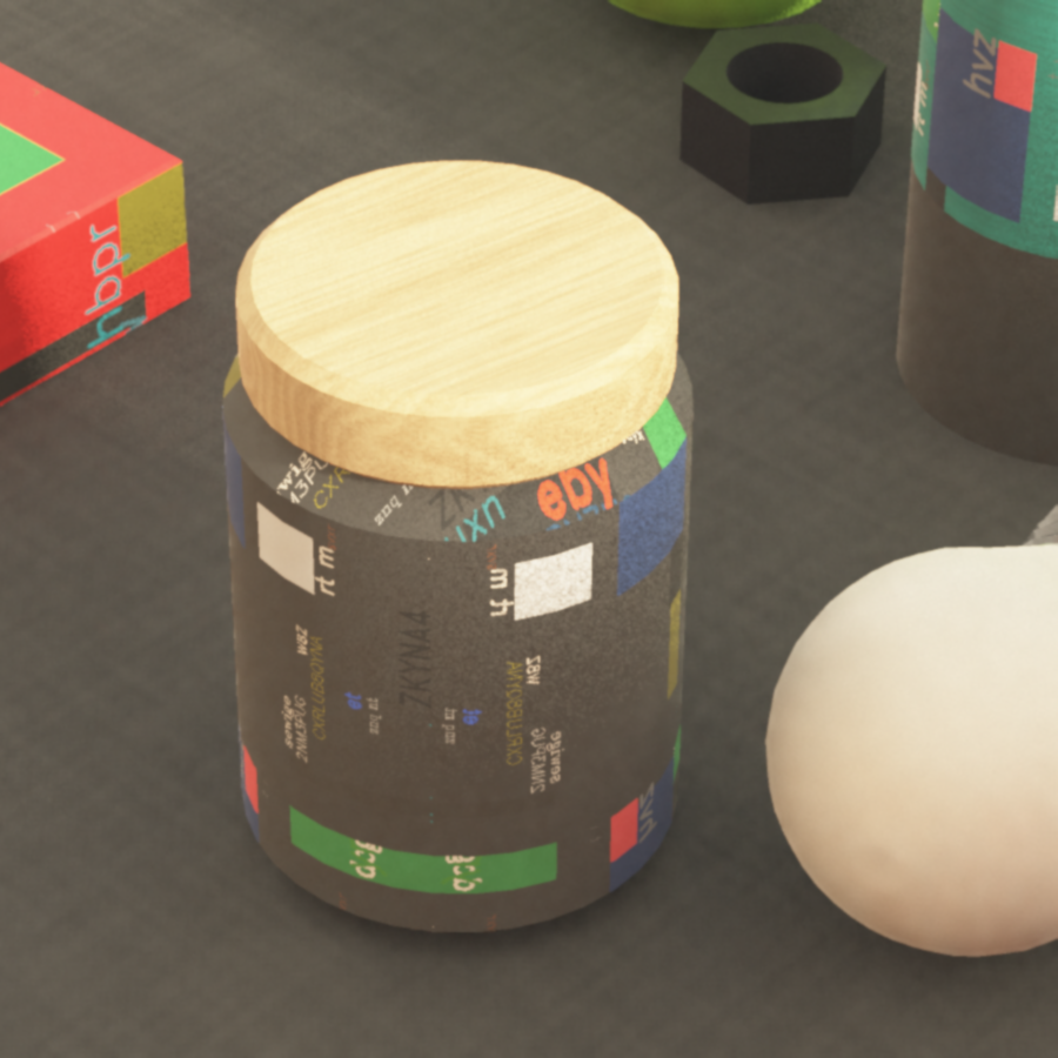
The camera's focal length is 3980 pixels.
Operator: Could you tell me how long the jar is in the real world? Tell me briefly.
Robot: The span of the jar along its longest direction is 107 mm.
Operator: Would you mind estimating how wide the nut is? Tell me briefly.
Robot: For the nut, the width is 36 mm.
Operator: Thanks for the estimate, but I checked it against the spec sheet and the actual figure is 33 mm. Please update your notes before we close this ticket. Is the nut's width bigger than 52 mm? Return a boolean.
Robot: false
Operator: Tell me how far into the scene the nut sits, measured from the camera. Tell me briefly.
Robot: The z-distance from the camera to the nut is 642 mm.
